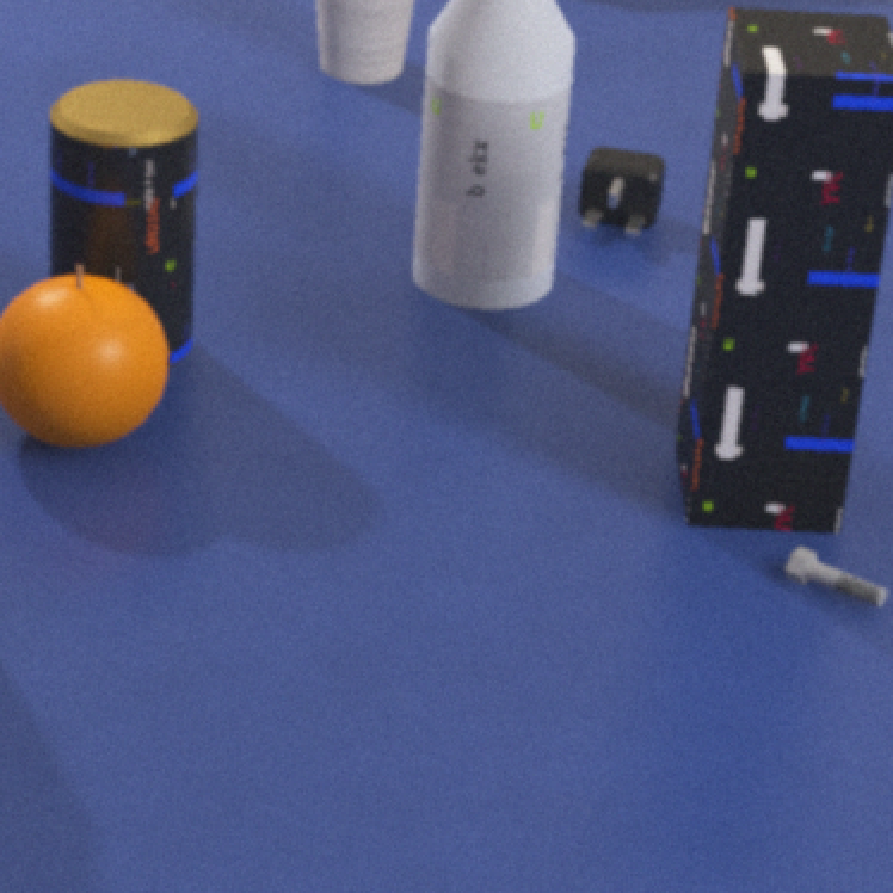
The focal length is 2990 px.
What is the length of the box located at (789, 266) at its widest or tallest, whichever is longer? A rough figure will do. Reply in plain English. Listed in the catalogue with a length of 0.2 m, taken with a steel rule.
Along its longest axis, the box located at (789, 266) measures 0.2 m.
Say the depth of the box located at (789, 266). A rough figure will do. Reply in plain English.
The distance from the camera to the box located at (789, 266) is 1.1 m.
